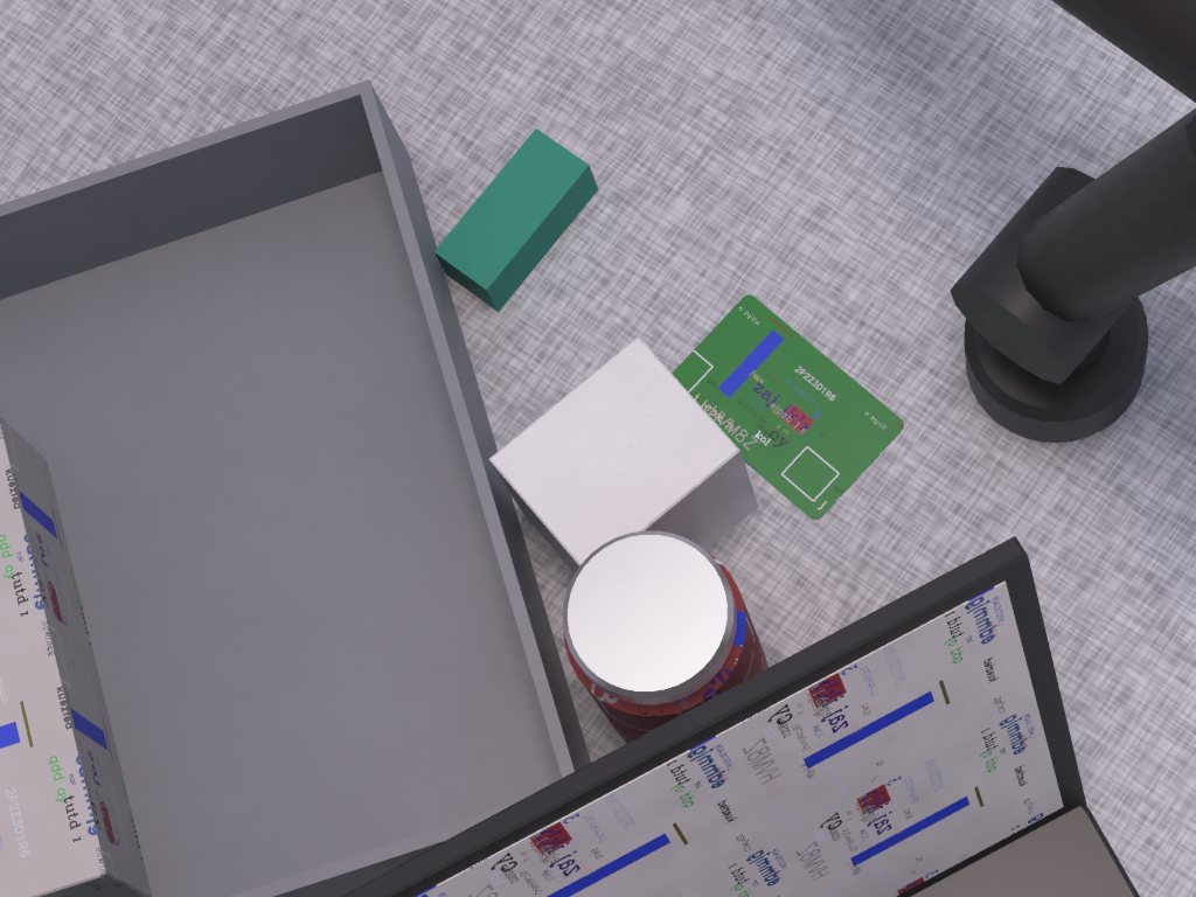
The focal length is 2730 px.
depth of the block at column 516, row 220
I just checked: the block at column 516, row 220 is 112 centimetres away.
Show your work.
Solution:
Depth = 112.0 cm (from the question)
There's nothing to calculate: the depth is 112.0 cm.
